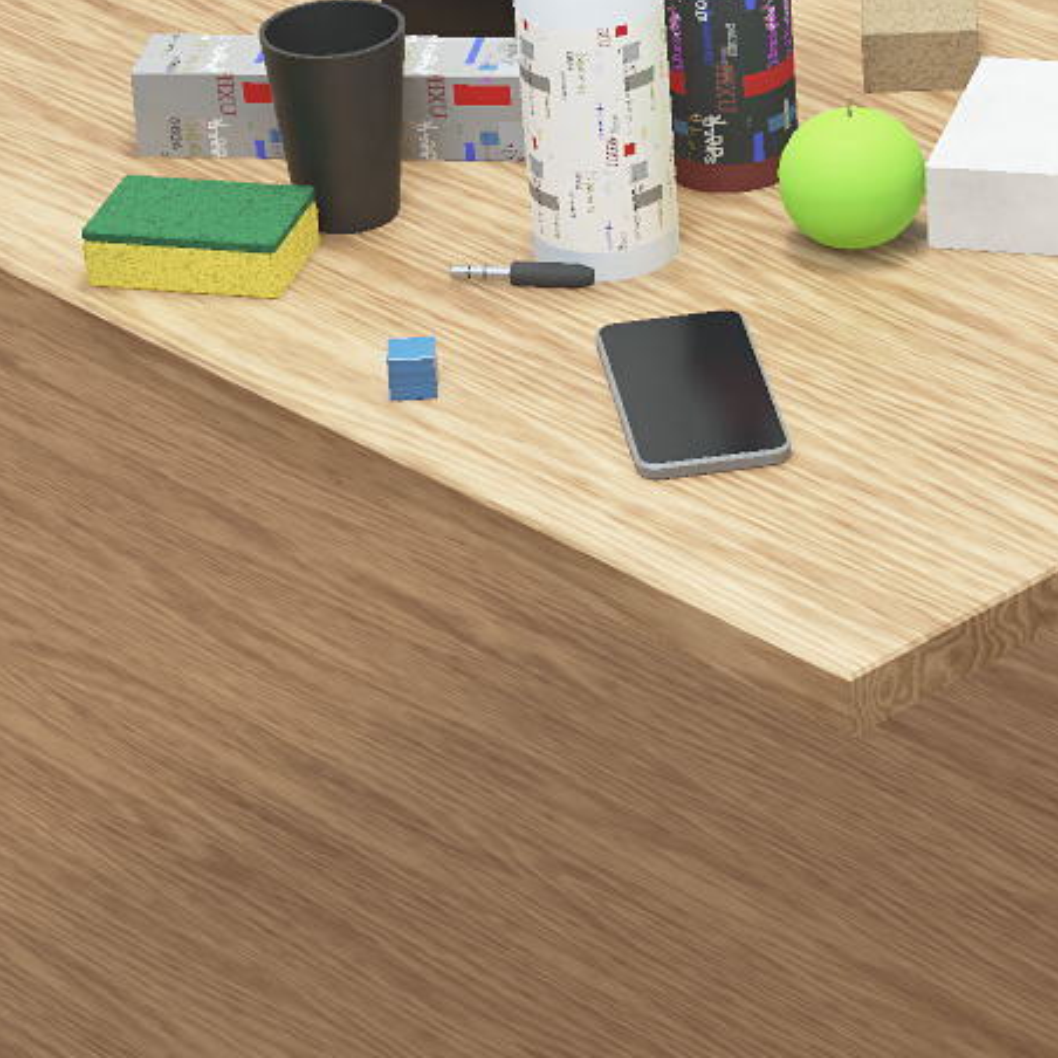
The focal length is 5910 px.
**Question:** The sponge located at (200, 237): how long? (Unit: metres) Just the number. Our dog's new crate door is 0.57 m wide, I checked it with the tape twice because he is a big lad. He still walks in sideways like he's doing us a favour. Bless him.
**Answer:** 0.11

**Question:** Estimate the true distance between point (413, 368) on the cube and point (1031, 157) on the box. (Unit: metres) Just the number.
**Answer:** 0.31

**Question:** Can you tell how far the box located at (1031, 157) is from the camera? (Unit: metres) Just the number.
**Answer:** 2.75

